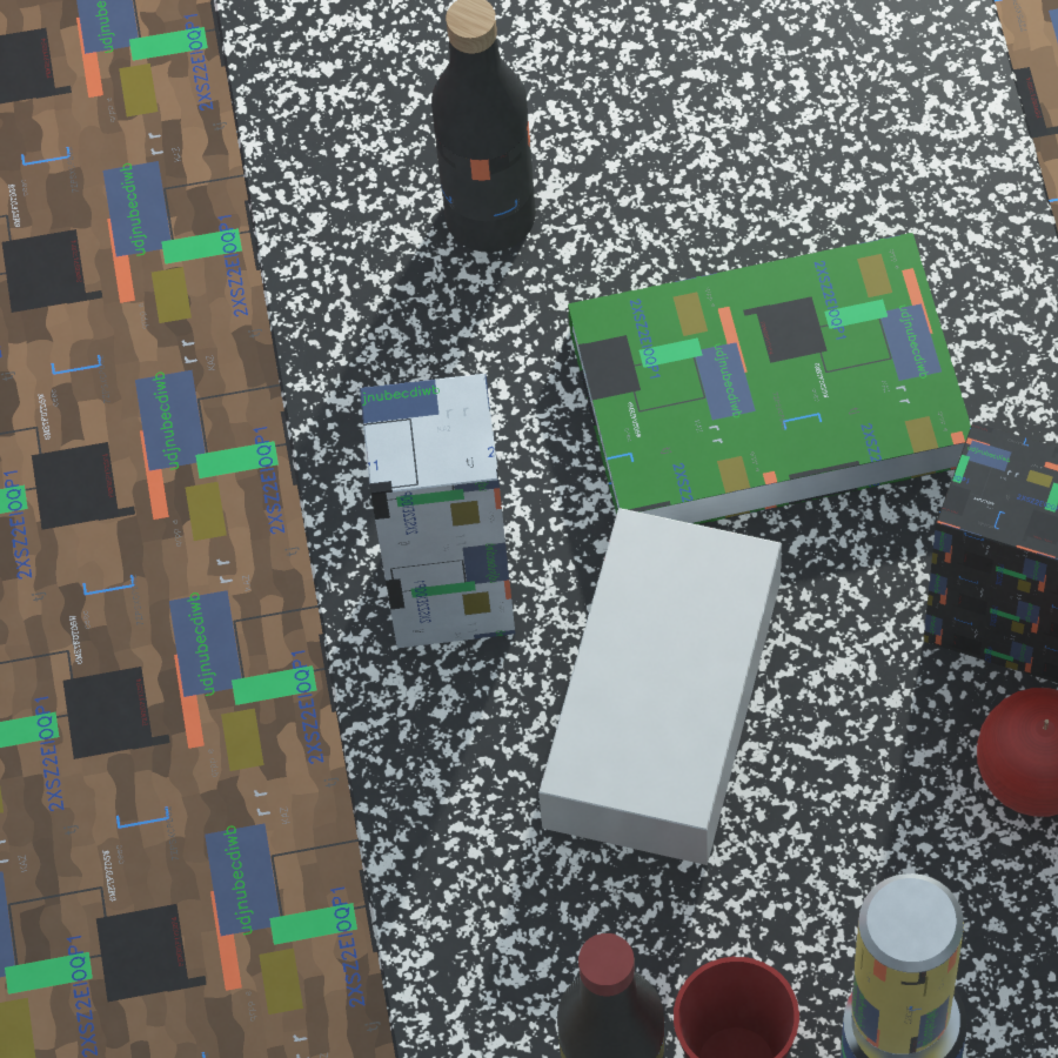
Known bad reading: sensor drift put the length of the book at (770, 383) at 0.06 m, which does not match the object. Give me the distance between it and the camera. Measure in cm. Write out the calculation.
Actual size: about 23.1 cm
Endpoints: (593, 422), (947, 347)
Size in the image = sqrt((947 - 593)^2 + (422 - 347)^2) = 362 px
Focal length: about 4040 px
Depth = focal length * actual size / size in the image = 4040 * 23.1 / 362 = 257.8 cm
